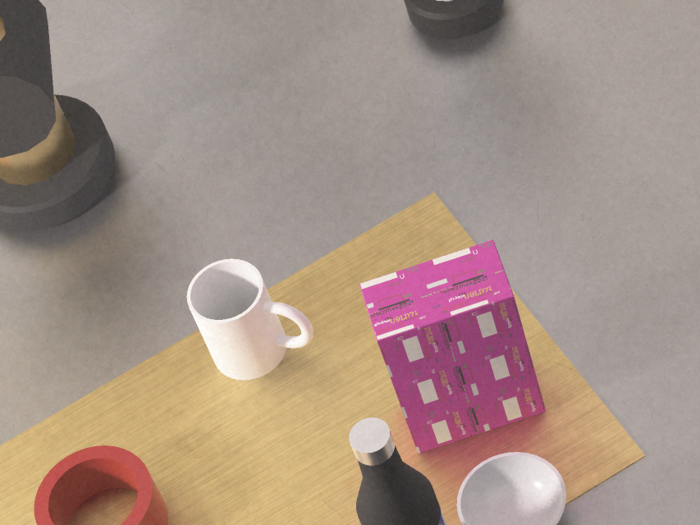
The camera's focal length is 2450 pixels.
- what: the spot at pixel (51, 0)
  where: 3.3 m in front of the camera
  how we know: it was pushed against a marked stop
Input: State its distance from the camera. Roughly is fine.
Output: 3.3 m
